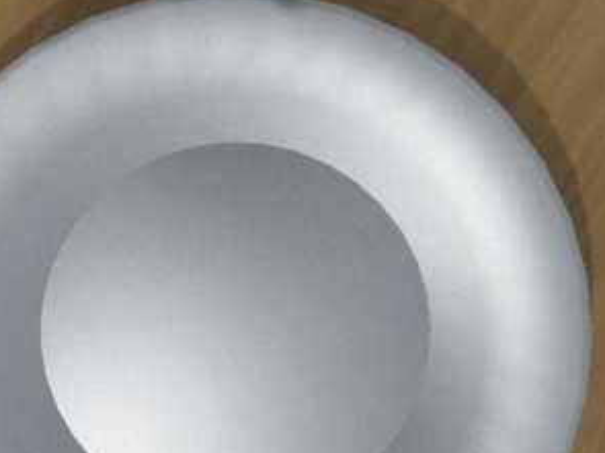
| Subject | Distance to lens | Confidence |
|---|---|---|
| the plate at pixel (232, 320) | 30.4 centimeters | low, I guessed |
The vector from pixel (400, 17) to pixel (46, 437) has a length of 17.7 centimeters.
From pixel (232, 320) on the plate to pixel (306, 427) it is 4.4 centimeters.
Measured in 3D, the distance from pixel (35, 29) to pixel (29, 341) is 10 centimeters.
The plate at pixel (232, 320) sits 30.2 centimeters from the camera.
